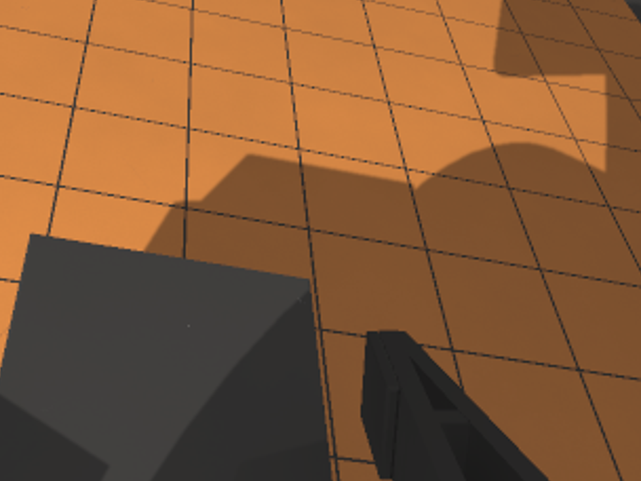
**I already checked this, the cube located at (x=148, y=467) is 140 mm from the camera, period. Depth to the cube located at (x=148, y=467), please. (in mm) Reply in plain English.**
The camera depth at the cube located at (x=148, y=467) is 140 mm.

